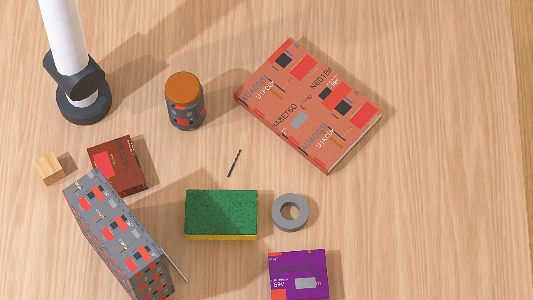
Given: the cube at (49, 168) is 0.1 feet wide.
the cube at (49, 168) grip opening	0.1 feet.
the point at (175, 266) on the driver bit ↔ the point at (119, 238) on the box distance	0.6 feet.
